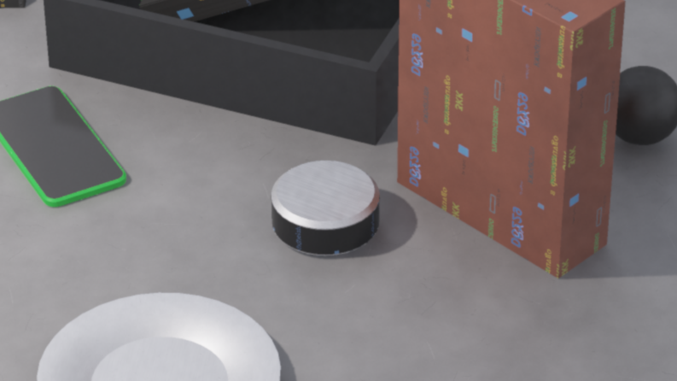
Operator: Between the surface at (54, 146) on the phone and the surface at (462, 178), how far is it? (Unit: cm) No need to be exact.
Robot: About 34 cm.
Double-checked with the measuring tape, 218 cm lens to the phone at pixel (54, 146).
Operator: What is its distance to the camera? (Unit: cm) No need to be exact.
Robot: 218 cm.
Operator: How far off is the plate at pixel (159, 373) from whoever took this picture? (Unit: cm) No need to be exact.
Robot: About 197 cm.
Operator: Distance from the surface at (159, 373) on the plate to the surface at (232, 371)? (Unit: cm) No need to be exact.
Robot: About 5 cm.
